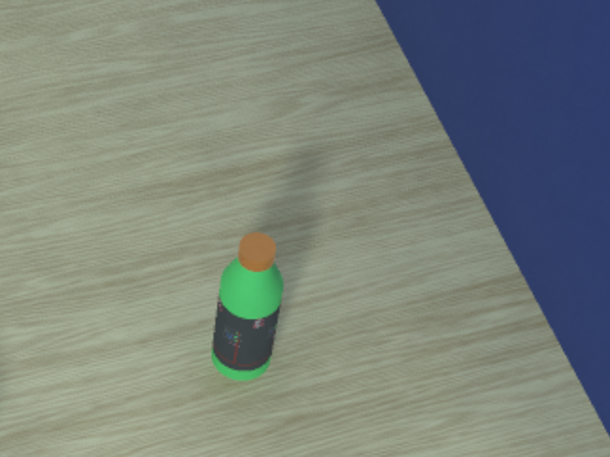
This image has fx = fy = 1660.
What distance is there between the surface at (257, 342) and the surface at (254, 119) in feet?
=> 1 ft
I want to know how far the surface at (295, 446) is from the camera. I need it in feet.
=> 4.6 ft
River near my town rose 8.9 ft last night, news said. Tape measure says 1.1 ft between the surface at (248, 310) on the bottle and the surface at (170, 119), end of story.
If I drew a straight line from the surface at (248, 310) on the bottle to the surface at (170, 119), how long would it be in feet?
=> 1.1 ft
